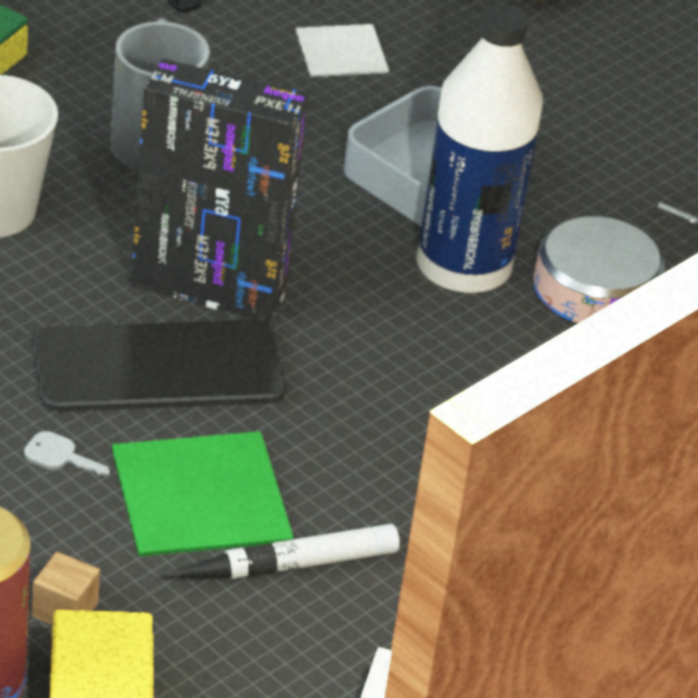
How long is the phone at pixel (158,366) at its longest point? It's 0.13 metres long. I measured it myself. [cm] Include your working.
True span = 13.0 cm, as given
Answer: 13.0 cm
